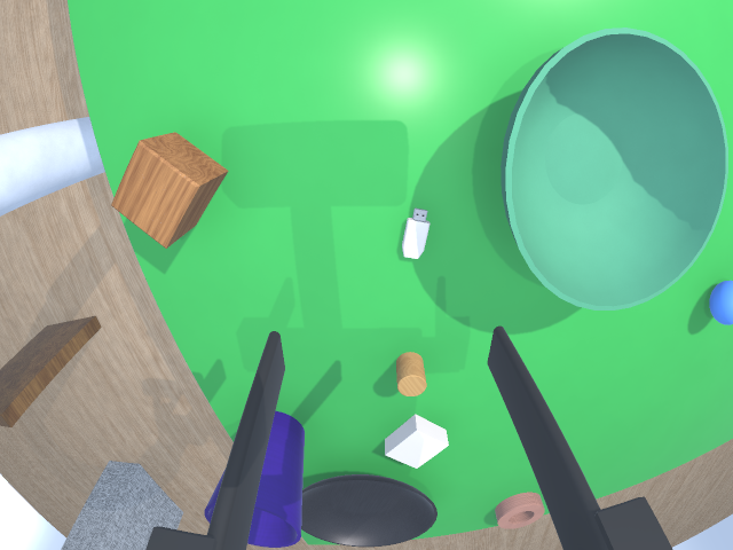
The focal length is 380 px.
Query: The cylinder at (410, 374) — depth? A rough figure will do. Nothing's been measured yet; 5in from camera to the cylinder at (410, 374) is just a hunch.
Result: Maybe 10in.
